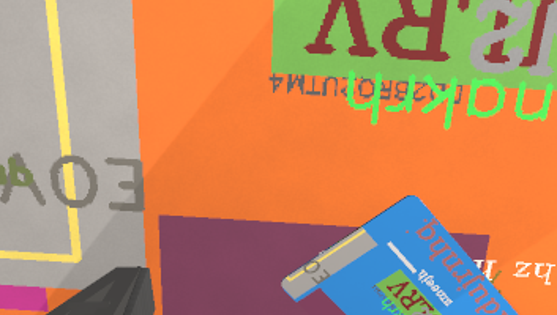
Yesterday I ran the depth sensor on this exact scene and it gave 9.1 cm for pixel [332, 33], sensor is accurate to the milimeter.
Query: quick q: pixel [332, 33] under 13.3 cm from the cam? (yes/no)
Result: yes
